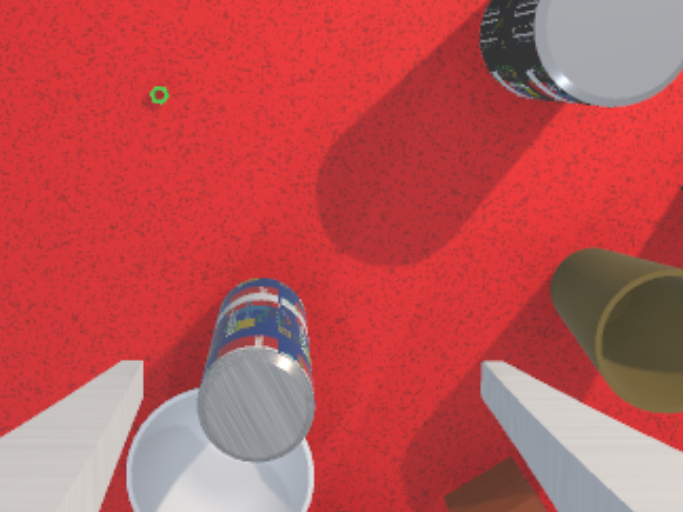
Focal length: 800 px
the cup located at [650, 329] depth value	0.48 metres
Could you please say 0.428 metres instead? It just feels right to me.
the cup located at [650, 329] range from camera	0.48 metres
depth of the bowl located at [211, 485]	0.514 metres
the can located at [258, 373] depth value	0.363 metres
